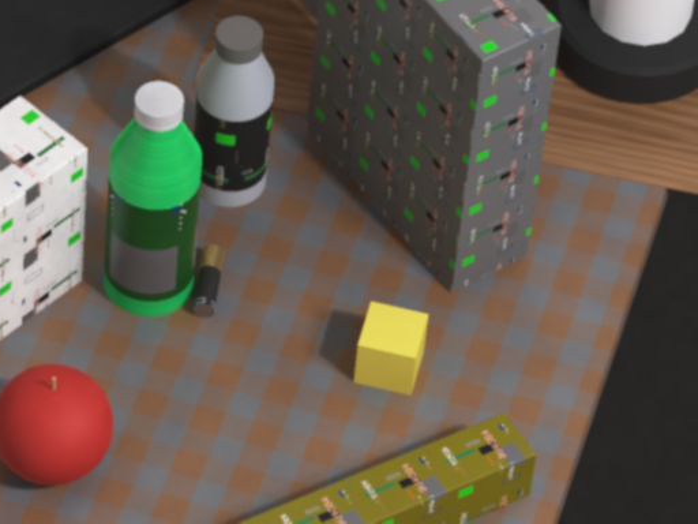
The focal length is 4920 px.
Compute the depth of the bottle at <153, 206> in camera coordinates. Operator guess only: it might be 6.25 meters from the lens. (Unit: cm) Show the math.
Real size ≈ 5.7 cm
Edge pixels: (107, 196), (198, 201)
Apparent size = √((198 − 107)² + (201 − 196)²) = 91 px
Depth = focal length × real size ÷ apparent size = 4920 × 5.7 ÷ 91 = 308.2 cm
